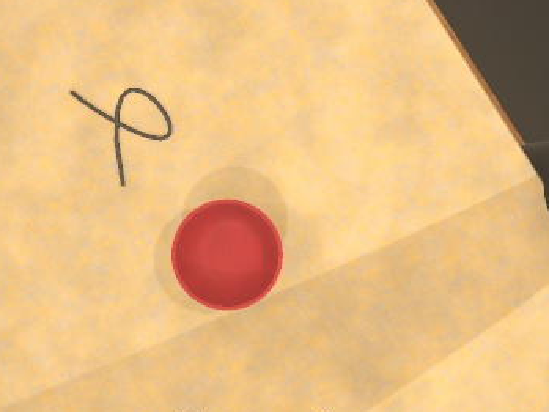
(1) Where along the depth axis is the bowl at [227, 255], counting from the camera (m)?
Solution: 0.425
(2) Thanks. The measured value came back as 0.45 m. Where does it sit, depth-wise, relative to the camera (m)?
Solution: 0.45
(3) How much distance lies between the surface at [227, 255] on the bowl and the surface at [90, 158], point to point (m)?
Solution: 0.144
